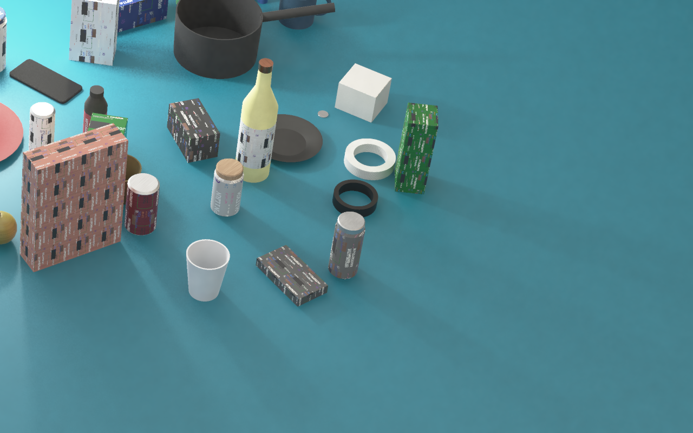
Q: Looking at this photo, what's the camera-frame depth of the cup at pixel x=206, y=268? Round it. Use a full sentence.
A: The z-distance from the camera to the cup at pixel x=206, y=268 is 4 m.
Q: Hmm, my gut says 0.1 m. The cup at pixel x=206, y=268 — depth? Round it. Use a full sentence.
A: The range from the camera to the cup at pixel x=206, y=268 is 4 m.
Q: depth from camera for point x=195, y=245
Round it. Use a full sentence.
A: The camera is separated from point x=195, y=245 by 4 m.
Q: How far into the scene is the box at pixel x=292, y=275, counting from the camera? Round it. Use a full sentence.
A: Relative to the camera, the box at pixel x=292, y=275 sits at a depth of 4.1 m.
